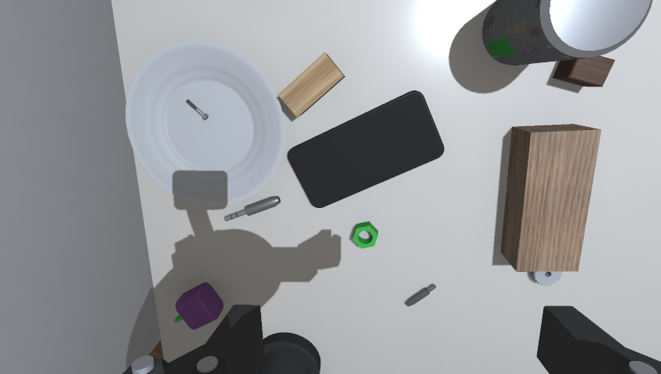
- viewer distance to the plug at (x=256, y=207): 39 cm
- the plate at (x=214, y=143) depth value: 39 cm
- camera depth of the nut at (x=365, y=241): 40 cm
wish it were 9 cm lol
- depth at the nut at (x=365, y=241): 40 cm
